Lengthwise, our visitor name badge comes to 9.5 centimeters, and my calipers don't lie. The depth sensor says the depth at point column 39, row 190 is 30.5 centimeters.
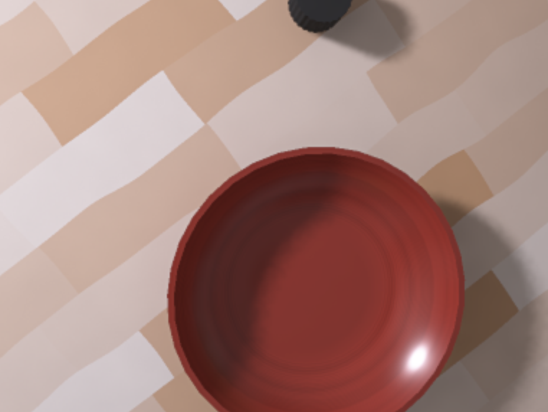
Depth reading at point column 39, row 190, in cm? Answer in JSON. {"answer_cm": 30.5}
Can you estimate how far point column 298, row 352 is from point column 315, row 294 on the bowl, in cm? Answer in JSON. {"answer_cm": 3.7}
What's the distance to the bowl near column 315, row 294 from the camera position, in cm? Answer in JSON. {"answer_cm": 32.5}
